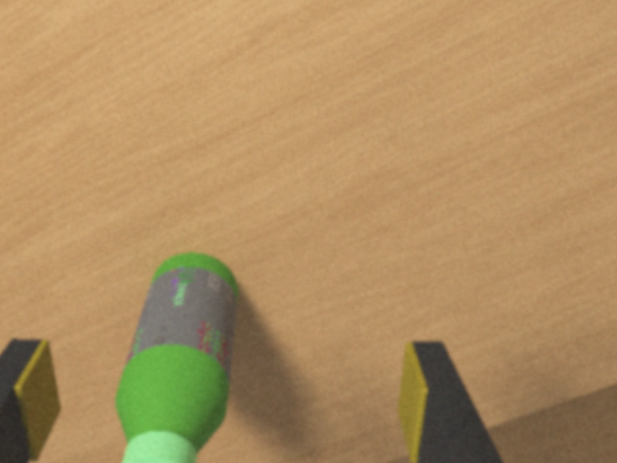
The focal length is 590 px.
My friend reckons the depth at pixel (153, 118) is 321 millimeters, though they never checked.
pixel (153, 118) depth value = 294 millimeters
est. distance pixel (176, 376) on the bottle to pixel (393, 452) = 233 millimeters
